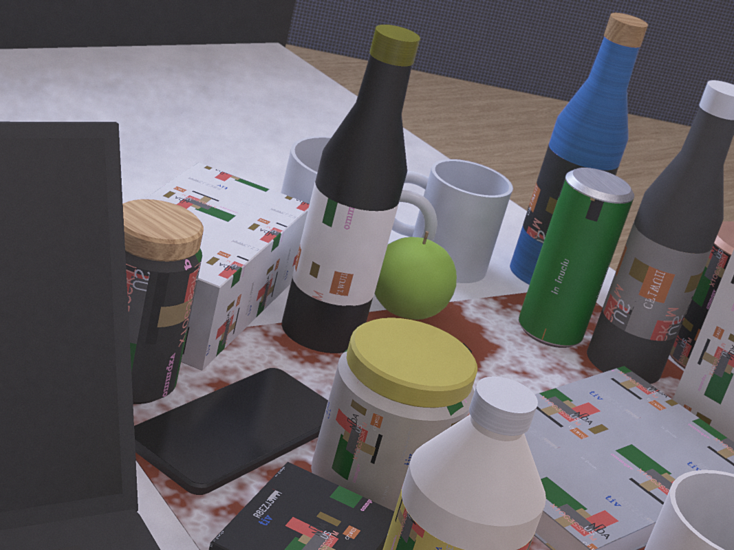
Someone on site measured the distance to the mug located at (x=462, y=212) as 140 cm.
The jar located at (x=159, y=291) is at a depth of 104.5 cm.
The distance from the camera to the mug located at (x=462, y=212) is 140 cm.
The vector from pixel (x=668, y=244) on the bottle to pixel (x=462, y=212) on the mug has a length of 23.1 cm.
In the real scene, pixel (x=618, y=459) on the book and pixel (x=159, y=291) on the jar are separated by 41.7 cm, point to point.
